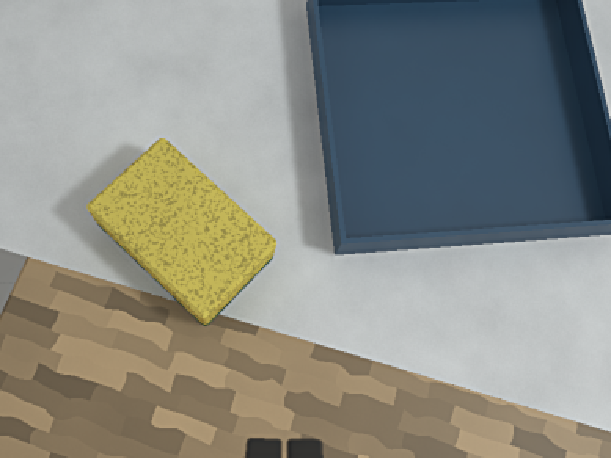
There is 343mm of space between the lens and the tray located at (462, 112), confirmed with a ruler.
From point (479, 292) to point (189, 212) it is 137mm.
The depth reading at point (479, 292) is 322mm.
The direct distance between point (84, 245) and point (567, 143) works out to 236mm.
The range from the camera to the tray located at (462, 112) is 343mm.
